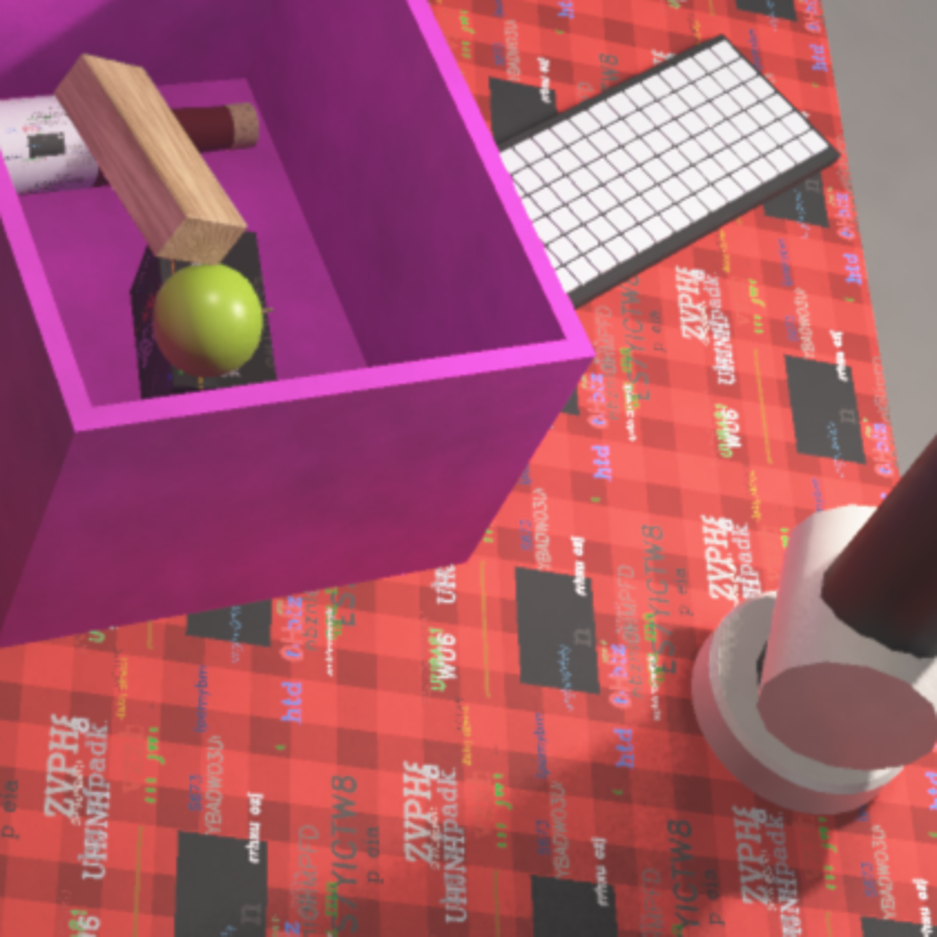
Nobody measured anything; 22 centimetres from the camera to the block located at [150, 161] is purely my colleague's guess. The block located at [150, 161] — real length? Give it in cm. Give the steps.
Depth ≈ 148.4 cm
Edge pixels: (80, 59), (216, 263)
Span in the image = √((216 - 80)² + (263 - 59)²) = 245 px
Focal length ≈ 2590 px
True span = depth · span in the image / focal length = 148.4 · 245 / 2590 = 14.0 cm
